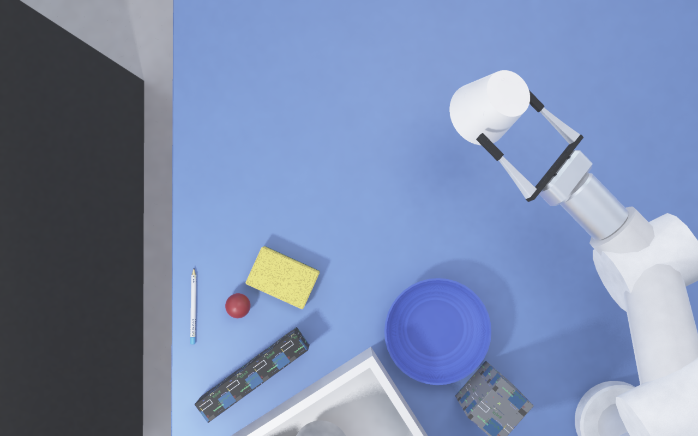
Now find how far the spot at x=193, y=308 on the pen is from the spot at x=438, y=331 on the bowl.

39.5 cm

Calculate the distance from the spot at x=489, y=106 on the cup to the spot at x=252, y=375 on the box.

54.7 cm

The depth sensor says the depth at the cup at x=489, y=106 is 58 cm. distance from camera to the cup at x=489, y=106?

58 cm

